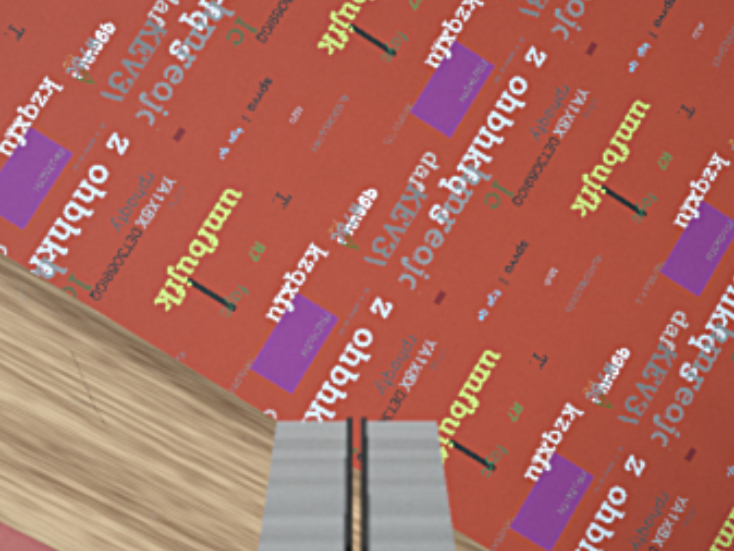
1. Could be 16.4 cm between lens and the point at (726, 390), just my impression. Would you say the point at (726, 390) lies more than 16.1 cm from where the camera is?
yes
